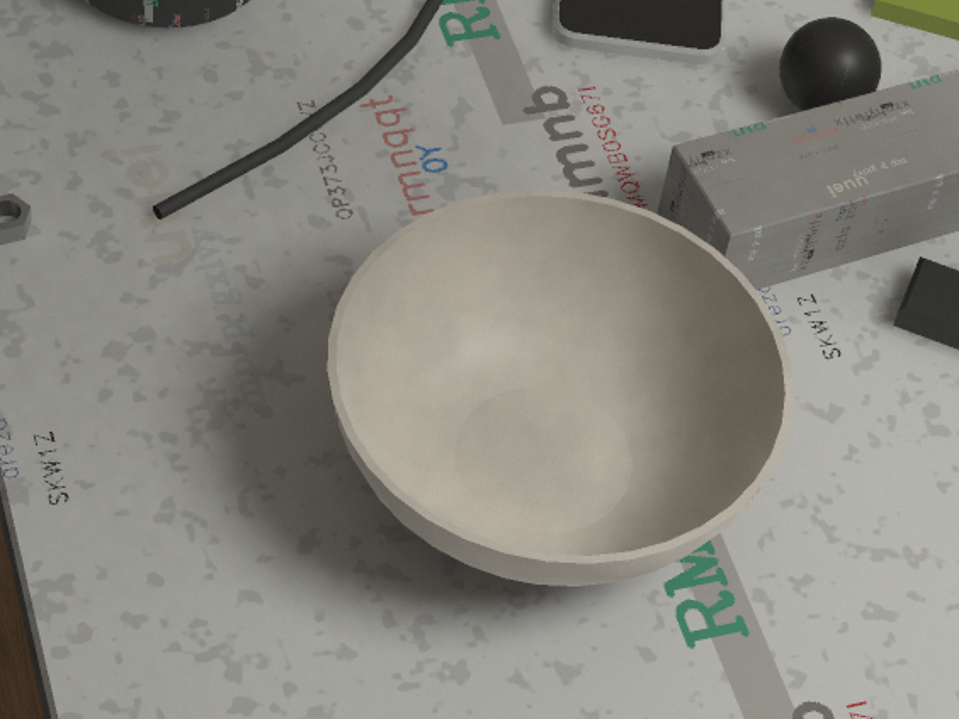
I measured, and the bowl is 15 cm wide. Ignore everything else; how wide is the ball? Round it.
4 cm
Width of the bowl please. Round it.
It's 15 cm, as stated.
